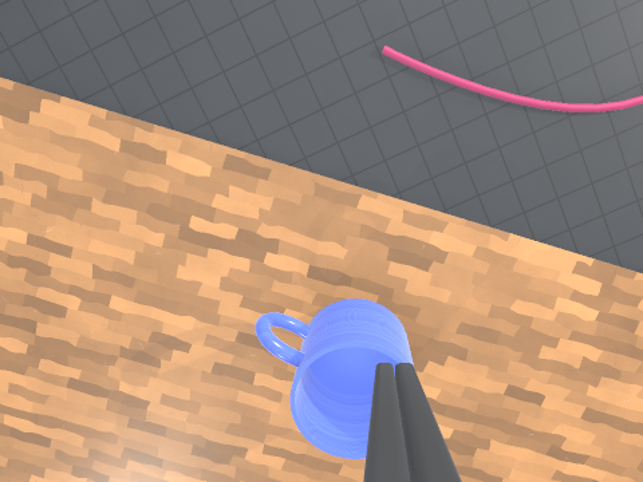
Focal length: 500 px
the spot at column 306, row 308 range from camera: 380 millimetres
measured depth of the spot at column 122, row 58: 348 millimetres
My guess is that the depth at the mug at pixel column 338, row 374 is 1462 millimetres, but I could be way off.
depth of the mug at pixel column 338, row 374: 387 millimetres
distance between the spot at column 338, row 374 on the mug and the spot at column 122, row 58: 274 millimetres
